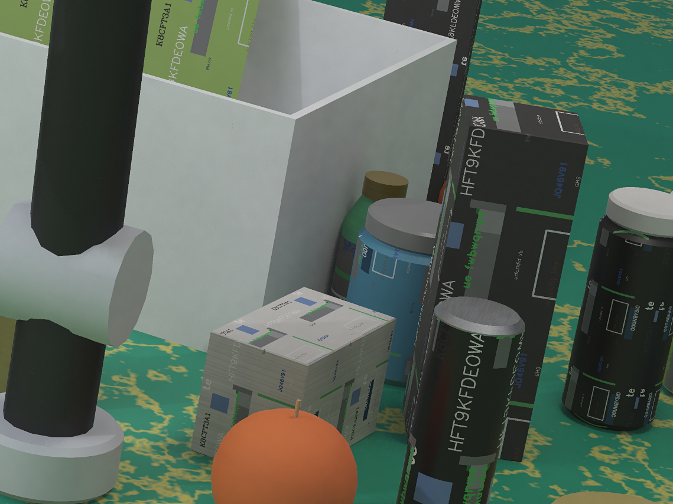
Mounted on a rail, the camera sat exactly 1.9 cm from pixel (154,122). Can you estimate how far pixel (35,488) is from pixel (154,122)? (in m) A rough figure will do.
0.3m

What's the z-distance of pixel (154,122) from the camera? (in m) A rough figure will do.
1.9 cm can't be right. It looks like about 1.9m.

